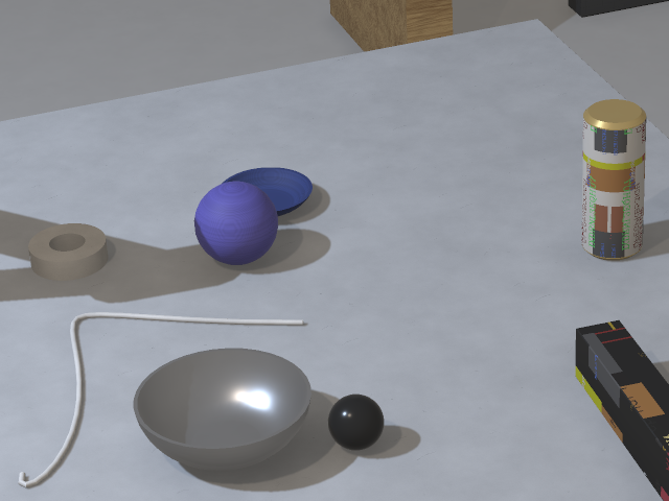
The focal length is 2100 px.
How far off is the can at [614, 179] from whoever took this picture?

1.78 m from the camera.

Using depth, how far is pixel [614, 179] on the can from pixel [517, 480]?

Roughly 0.34 m.

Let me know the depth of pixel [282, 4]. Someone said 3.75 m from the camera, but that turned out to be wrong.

That's 4.03 m.

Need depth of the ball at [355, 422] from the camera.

The ball at [355, 422] sits about 1.57 m away.

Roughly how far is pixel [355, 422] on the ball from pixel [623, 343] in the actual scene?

Roughly 0.22 m.

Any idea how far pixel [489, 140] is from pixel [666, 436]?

~0.58 m

